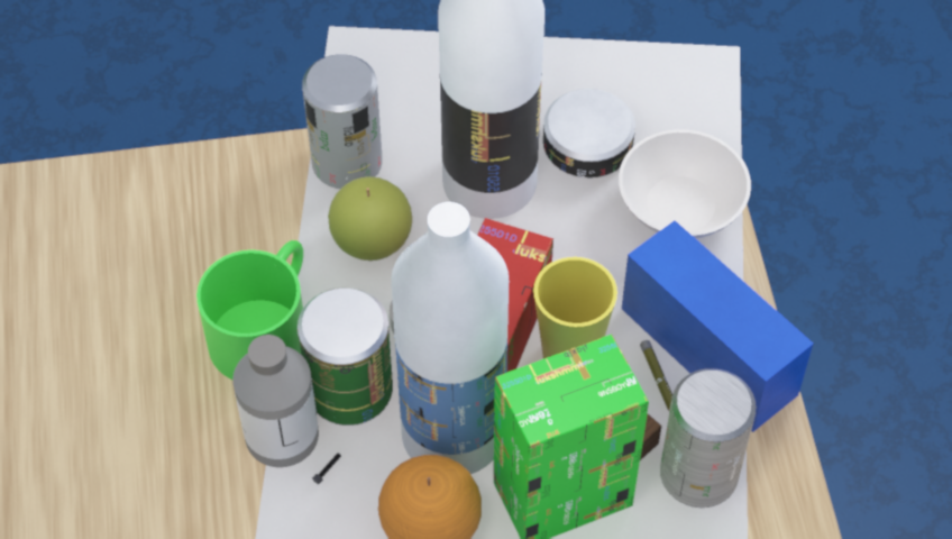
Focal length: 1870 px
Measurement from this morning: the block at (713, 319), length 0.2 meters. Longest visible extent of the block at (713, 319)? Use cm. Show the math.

True size = 20.0 cm (from the question)
So the length is 20.0 cm.
